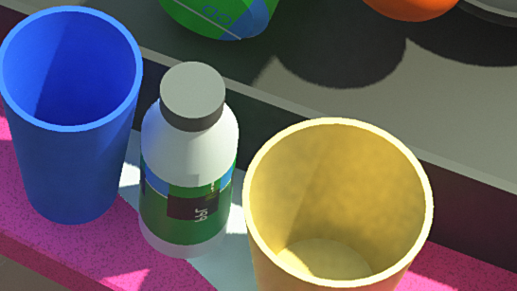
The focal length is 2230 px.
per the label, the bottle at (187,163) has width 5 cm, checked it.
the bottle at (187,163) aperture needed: 5 cm.
